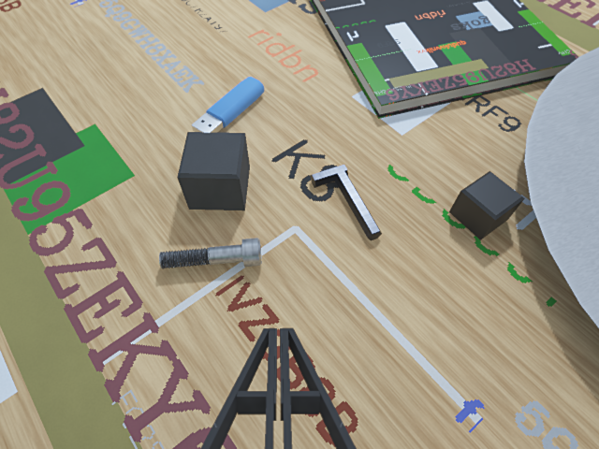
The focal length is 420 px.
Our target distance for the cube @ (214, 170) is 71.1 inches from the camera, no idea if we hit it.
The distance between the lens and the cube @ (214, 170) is 7.2 inches.
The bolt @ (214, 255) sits 7.1 inches from the camera.
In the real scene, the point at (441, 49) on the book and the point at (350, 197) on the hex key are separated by 4.8 inches, point to point.
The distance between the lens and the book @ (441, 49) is 10.1 inches.
